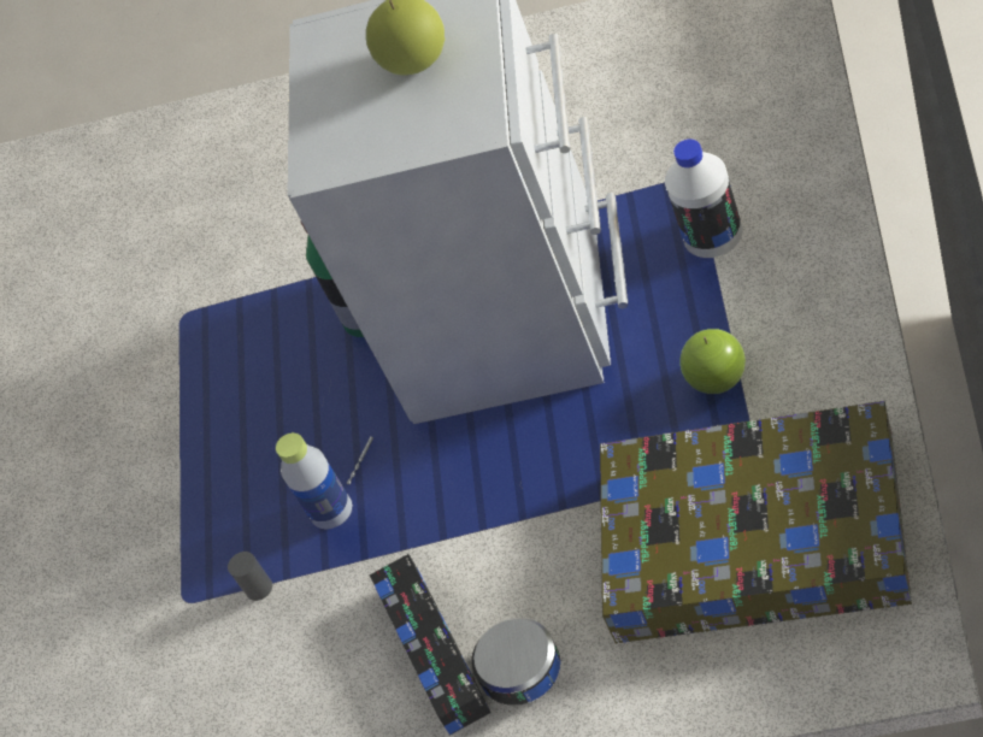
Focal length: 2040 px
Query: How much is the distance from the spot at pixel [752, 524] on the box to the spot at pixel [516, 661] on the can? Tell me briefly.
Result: That's roughly 27 cm.
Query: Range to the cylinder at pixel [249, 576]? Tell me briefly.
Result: It's about 215 cm away.
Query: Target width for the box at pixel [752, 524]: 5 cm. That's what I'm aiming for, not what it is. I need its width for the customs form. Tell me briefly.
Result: I'd put it at 30 cm.
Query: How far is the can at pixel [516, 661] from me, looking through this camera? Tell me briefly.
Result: The depth is 202 cm.
